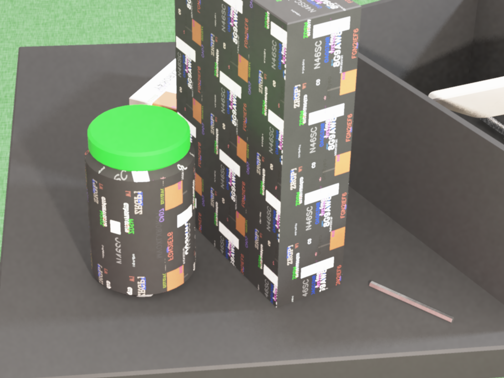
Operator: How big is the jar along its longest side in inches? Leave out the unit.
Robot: 5.4
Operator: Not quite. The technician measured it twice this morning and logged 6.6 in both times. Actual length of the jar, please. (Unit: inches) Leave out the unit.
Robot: 6.6
